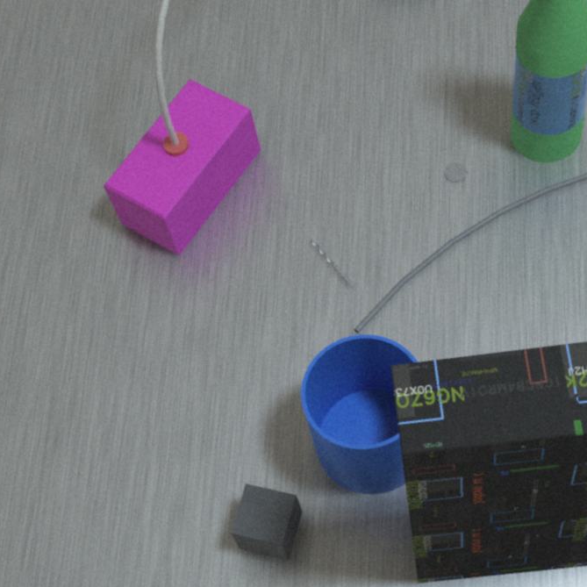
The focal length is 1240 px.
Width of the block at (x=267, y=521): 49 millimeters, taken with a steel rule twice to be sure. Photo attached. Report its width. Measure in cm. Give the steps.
True size = 4.9 cm (from the question)
No estimate is needed, so the answer is 4.9 cm.
